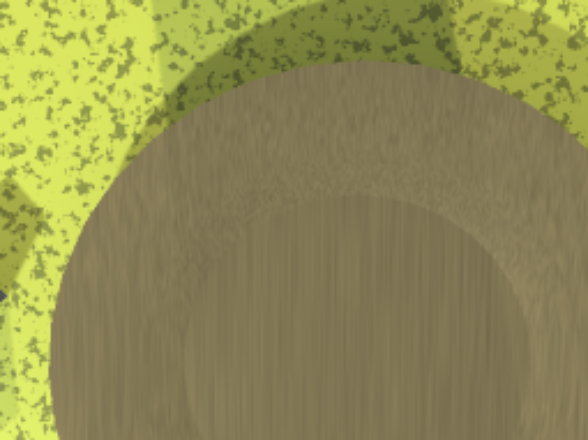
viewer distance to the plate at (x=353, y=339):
11 in
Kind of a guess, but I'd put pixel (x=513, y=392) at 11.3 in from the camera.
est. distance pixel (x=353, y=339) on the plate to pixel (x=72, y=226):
4.2 in
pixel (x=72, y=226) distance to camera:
10.7 in
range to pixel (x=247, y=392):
11.1 in
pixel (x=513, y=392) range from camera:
11.2 in
